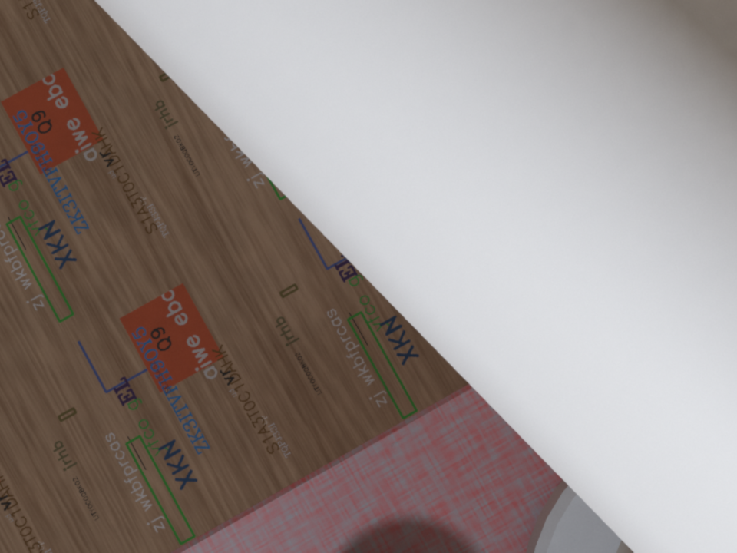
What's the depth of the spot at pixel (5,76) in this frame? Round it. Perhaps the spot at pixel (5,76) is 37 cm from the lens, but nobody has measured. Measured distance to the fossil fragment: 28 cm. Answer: 151 cm
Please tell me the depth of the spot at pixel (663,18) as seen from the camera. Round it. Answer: 24 cm
